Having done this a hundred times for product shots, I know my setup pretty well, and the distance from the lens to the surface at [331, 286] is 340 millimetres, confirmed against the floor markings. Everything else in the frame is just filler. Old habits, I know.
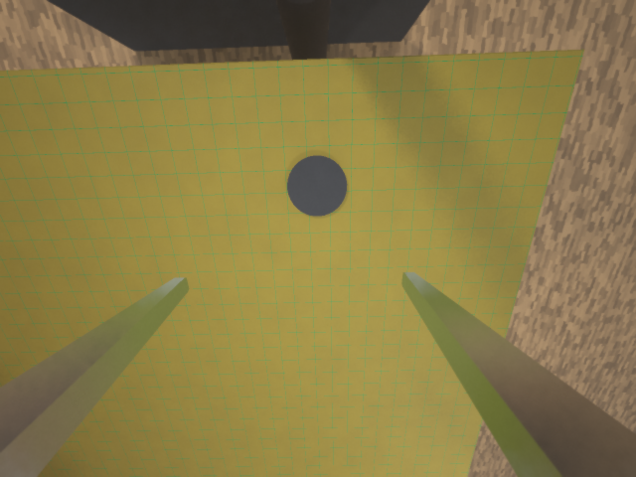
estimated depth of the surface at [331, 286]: 340 millimetres
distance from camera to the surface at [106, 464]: 469 millimetres
